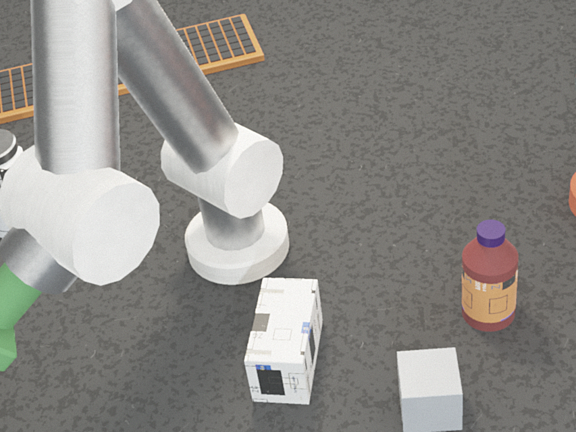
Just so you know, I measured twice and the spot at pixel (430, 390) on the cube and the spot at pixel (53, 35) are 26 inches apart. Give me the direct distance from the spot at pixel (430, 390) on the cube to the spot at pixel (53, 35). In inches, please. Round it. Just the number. 26
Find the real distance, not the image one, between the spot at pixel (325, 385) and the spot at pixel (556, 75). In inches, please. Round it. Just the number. 33
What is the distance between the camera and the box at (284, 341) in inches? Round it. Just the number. 57
